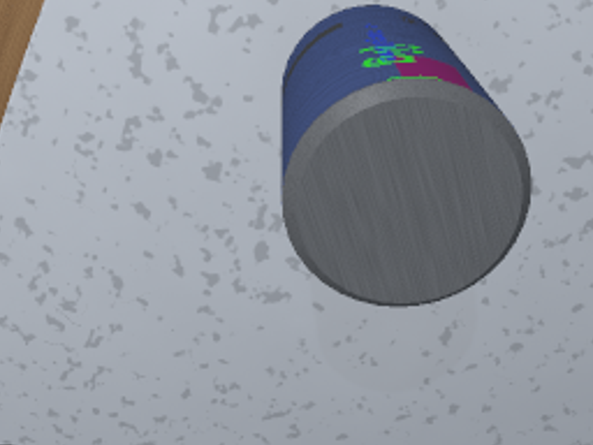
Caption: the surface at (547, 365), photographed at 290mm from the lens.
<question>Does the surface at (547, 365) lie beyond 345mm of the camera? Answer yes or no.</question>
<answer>No.</answer>
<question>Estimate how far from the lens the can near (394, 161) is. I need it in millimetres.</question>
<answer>Depth: 157mm.</answer>
